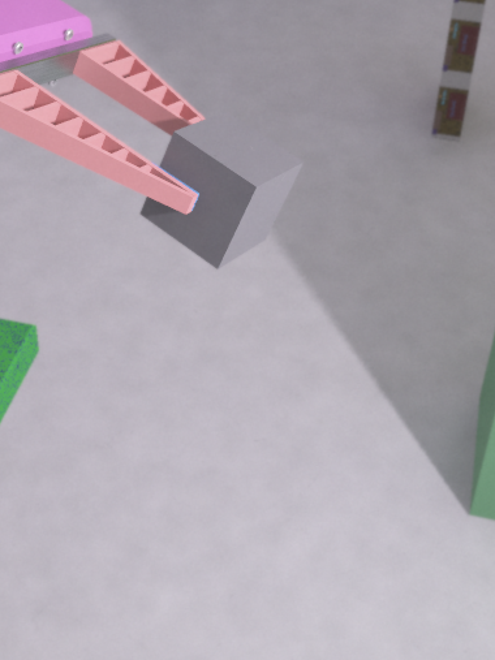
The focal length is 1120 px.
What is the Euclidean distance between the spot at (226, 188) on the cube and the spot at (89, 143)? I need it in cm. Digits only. 5.4
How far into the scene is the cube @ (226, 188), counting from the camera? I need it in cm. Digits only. 40.8
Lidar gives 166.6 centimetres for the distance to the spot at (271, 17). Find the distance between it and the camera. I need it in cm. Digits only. 166.6
